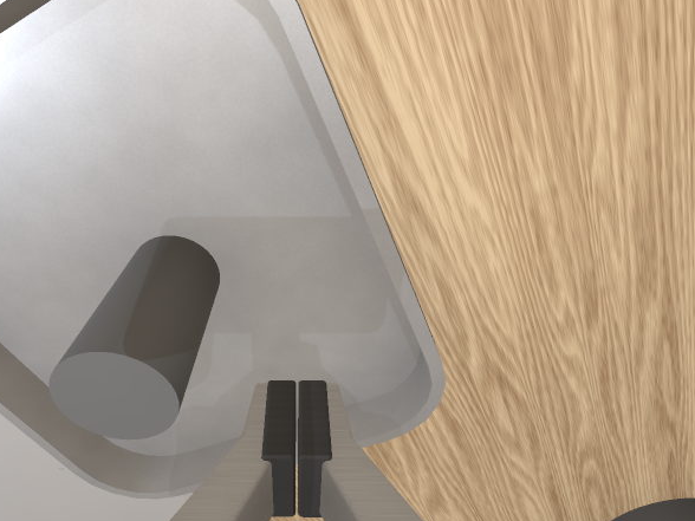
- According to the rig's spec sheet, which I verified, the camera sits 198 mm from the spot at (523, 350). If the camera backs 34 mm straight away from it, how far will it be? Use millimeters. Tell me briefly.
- That comes to 232 mm.
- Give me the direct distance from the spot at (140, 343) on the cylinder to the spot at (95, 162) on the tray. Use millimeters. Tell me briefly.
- Straight line: 70 mm.
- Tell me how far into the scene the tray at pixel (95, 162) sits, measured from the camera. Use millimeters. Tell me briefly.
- 134 mm from the camera.
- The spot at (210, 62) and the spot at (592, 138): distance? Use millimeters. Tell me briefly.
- It comes to 125 mm.
